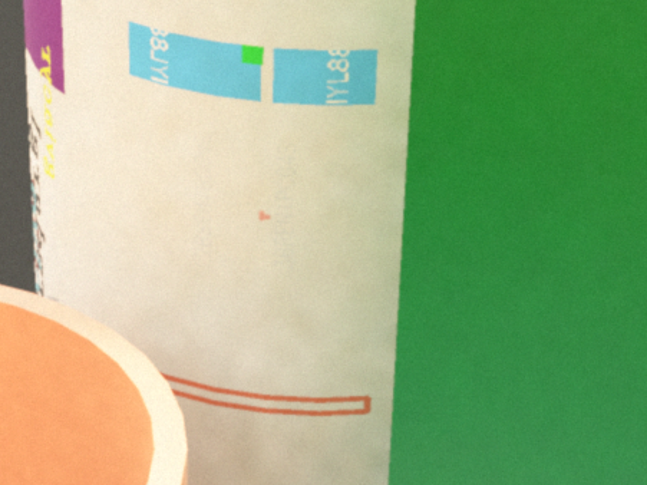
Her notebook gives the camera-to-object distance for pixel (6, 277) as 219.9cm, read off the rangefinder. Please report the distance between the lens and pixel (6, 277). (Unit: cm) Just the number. 219.9
